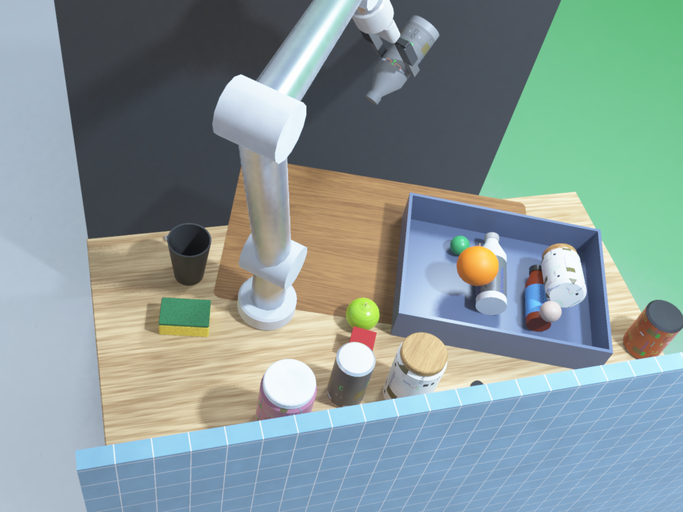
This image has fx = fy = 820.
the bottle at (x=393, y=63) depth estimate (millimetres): 1622
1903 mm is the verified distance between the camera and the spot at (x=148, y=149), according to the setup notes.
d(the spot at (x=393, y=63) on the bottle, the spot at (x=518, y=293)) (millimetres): 521
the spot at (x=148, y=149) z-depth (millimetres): 1903
